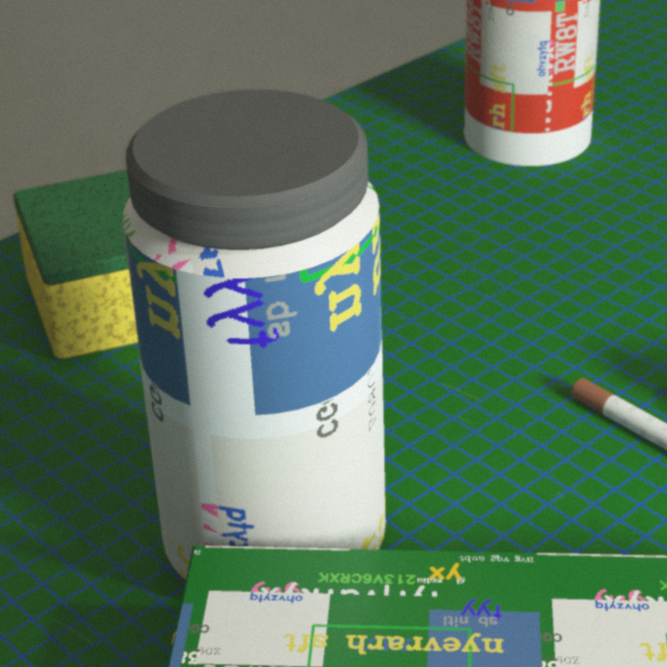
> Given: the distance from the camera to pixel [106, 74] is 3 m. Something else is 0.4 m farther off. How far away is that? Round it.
3.4 m.
